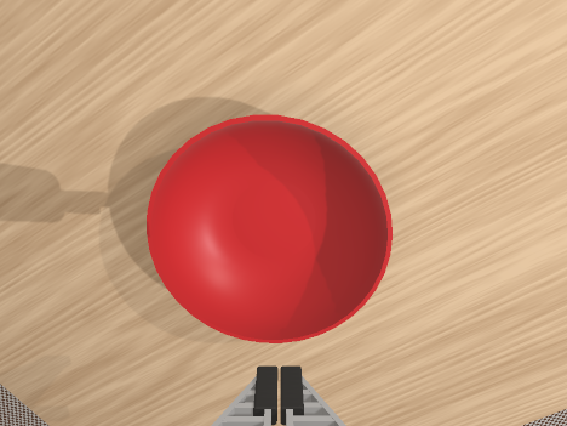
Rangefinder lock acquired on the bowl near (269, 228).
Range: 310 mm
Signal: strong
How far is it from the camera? 310 mm.
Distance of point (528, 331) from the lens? 334 mm.
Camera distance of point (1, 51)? 283 mm.
